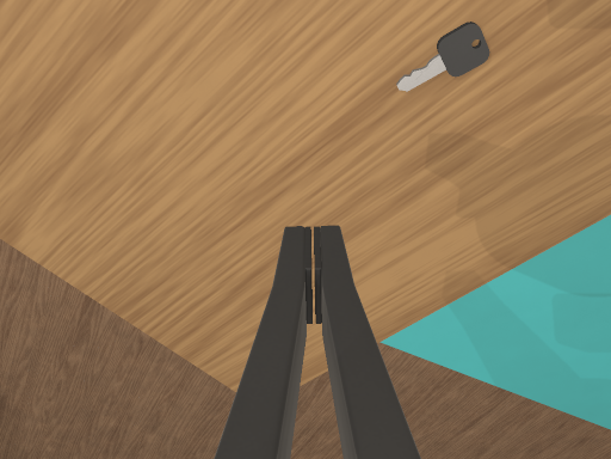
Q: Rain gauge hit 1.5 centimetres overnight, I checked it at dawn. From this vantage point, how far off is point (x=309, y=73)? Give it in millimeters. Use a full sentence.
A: The camera sees point (x=309, y=73) at a depth of 232 millimeters.
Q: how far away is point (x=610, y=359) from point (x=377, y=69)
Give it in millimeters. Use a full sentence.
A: As the crow flies, point (x=377, y=69) to point (x=610, y=359) is 262 millimeters.
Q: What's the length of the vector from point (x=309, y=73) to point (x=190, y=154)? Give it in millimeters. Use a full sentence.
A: The distance from point (x=309, y=73) to point (x=190, y=154) is 73 millimeters.
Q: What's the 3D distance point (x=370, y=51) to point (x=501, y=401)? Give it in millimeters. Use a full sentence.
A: A straight line from point (x=370, y=51) to point (x=501, y=401) would be 1523 millimeters long.
